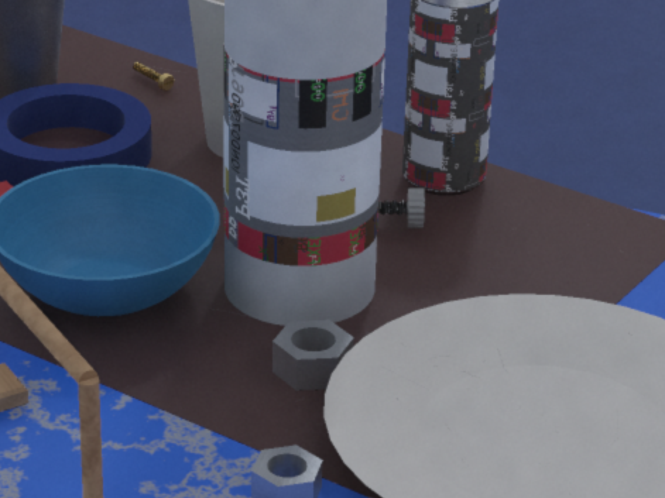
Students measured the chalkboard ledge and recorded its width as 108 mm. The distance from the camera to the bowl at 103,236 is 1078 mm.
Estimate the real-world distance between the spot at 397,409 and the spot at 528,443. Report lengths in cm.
5.9 cm

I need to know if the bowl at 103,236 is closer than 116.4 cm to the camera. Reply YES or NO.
YES

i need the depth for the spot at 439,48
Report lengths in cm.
109.5 cm

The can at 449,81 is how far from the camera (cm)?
110.3 cm

